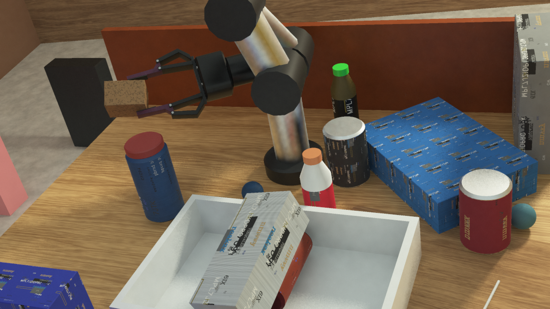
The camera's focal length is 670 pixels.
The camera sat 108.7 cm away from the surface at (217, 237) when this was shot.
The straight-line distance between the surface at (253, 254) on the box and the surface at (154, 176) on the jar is 30.4 cm.
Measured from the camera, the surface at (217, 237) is 108.7 cm away.
